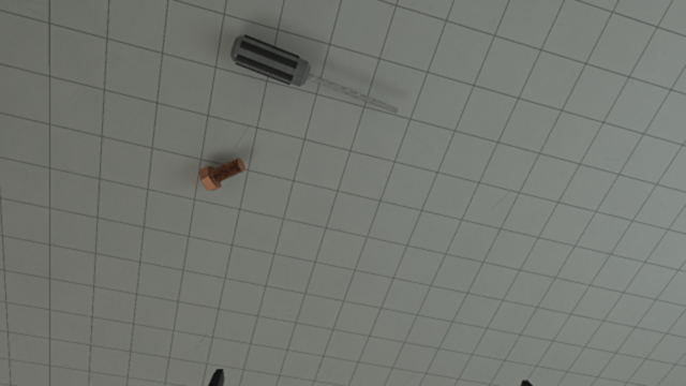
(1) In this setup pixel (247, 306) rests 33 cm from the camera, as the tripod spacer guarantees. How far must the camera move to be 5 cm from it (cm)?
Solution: 28 cm
